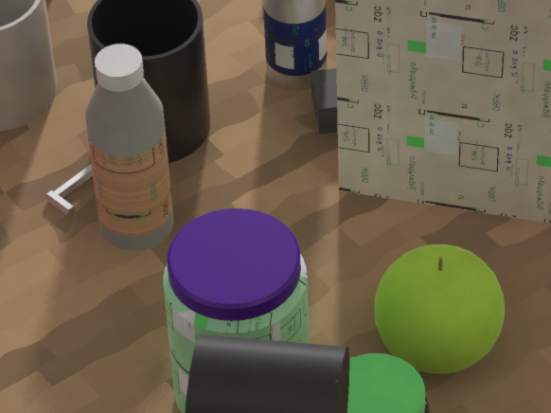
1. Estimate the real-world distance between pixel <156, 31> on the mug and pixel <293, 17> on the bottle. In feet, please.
about 0.3 feet
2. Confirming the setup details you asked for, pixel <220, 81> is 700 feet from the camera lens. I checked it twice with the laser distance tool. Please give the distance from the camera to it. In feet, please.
About 5.6 feet, going by the photo. Is 700 feet a typo?
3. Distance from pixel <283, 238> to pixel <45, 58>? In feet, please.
about 1 foot
